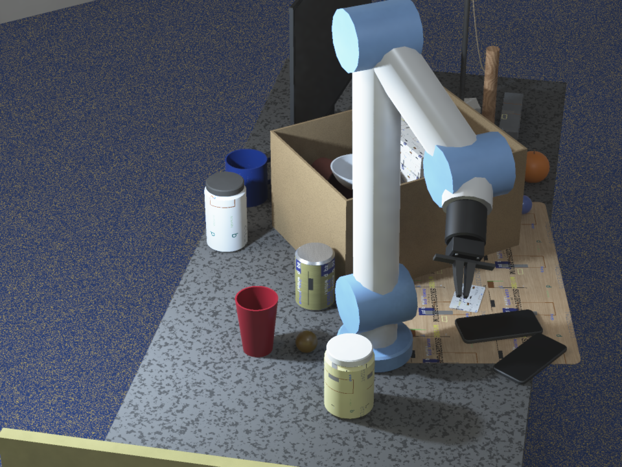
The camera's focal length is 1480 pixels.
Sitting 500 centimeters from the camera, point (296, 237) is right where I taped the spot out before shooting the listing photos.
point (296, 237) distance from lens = 500 centimeters
